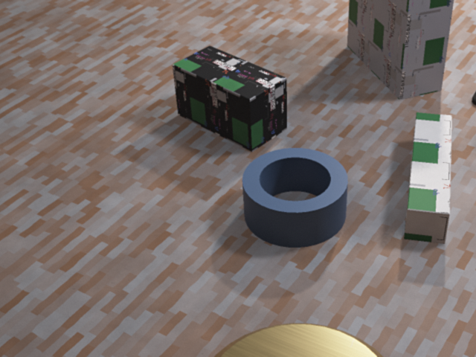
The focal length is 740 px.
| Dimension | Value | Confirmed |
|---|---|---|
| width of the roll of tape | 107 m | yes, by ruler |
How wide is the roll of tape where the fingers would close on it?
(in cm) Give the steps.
107 m can't be right, so I'll go by the picture.
Depth ≈ 76.5 cm
Edges: (243, 197), (346, 197)
Apparent size = 346 − 243 = 103 px
True size = depth × apparent size / focal length = 76.5 × 103 / 740 = 10.6 cm
